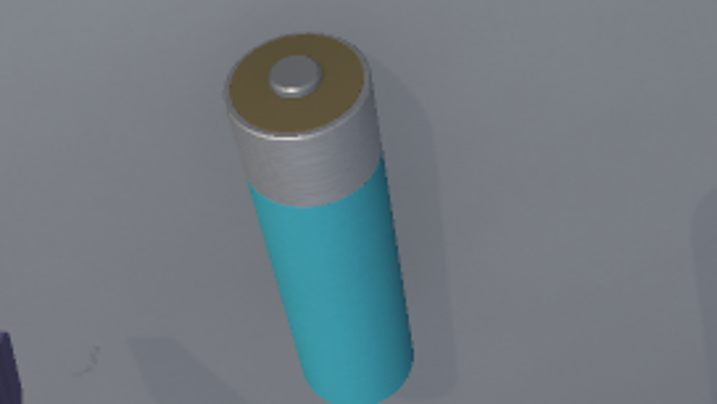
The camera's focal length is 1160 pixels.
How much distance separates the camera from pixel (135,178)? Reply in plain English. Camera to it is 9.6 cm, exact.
Using the given value, 9.6 cm.

